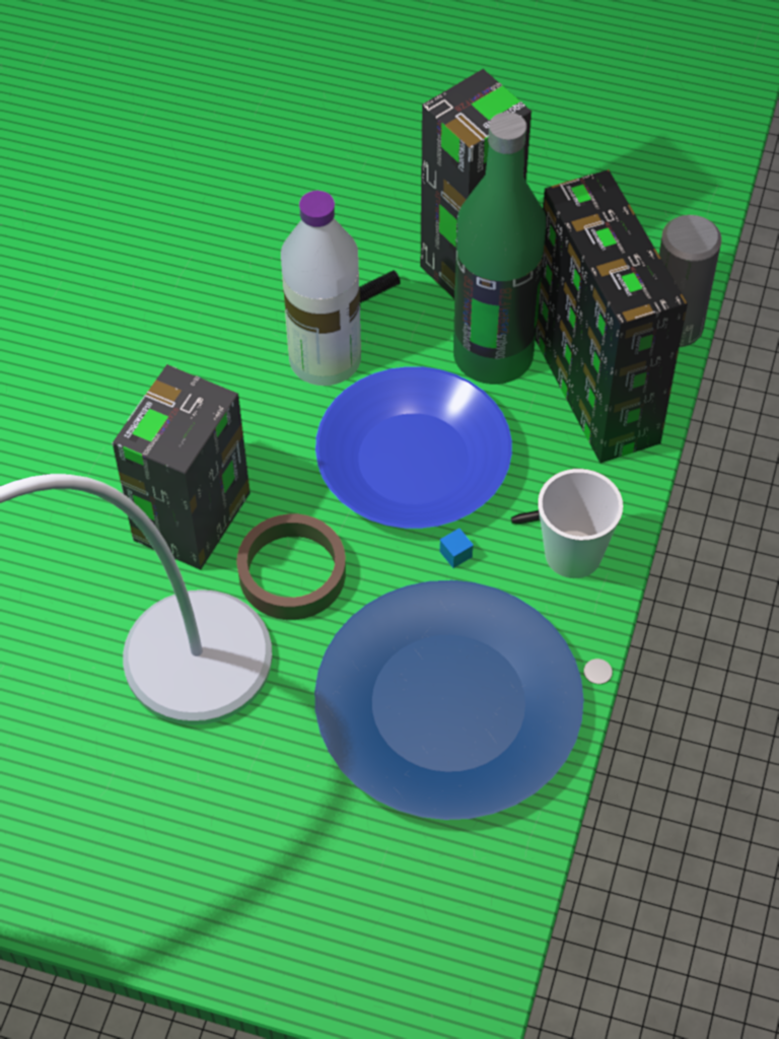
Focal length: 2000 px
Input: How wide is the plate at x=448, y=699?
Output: The true width of the plate at x=448, y=699 is 22 centimetres.
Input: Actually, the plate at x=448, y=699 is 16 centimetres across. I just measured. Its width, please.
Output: The span of the plate at x=448, y=699 from edge to edge is 16 centimetres.
